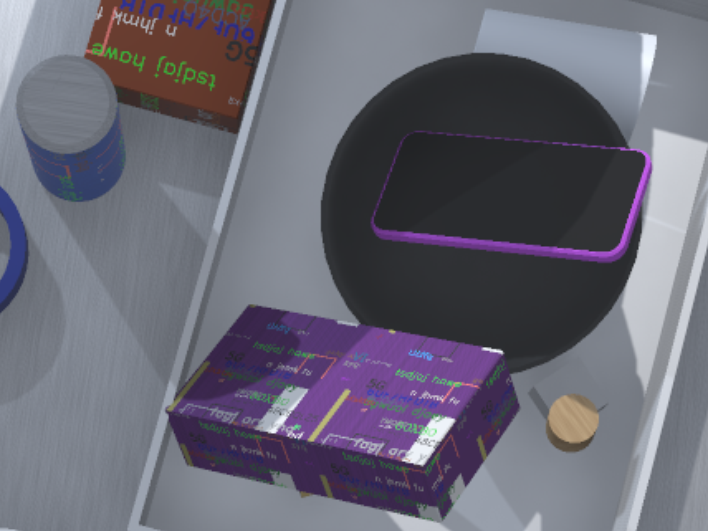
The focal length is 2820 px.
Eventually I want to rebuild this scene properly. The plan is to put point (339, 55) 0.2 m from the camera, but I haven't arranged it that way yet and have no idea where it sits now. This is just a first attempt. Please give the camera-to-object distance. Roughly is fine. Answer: 1.6 m
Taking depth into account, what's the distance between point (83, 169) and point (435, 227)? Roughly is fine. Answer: 0.2 m
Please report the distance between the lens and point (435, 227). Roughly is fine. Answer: 1.5 m
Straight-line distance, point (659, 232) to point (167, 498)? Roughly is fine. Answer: 0.3 m
